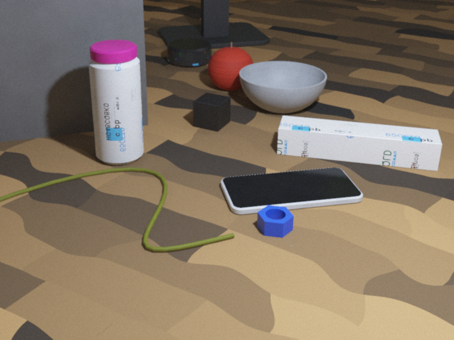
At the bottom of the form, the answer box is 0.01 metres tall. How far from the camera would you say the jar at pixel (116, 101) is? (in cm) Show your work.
True size: about 5.9 cm
Edge pixels: (92, 104), (141, 100)
Size in pixels = sqrt((141 - 92)^2 + (104 - 100)^2) = 49 px
Focal length: about 590 px
Distance from the camera = focal length * true size / size in pixels = 590 * 5.9 / 49 = 71.0 cm
